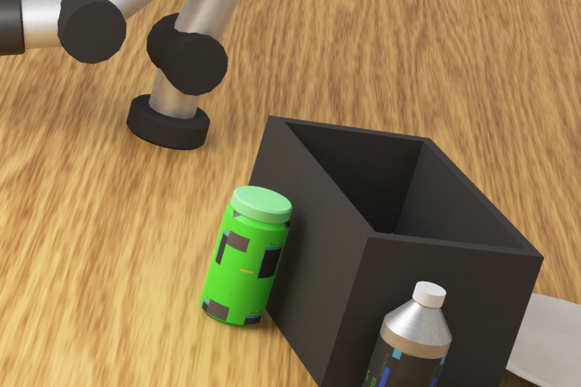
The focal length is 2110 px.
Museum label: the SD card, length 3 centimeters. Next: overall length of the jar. around 15 centimeters
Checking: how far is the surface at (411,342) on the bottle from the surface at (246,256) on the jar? The distance is about 22 centimeters.
